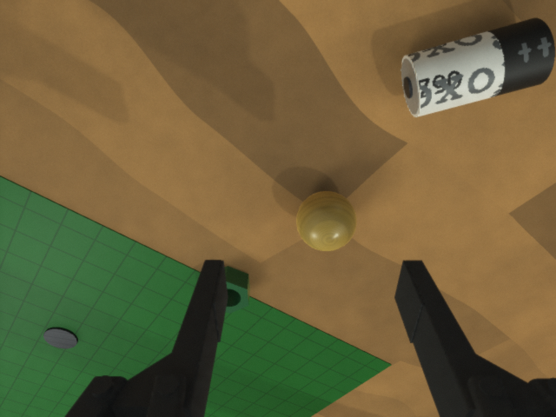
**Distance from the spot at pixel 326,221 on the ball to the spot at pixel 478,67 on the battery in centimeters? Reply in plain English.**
Around 8.8 cm, point to point.

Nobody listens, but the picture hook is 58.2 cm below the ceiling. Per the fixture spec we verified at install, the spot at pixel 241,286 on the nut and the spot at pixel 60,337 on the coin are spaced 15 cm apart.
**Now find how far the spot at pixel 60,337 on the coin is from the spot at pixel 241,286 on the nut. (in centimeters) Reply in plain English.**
Straight line: 15 cm.

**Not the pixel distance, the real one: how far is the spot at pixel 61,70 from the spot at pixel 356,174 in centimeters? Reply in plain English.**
I get 14.6 cm.

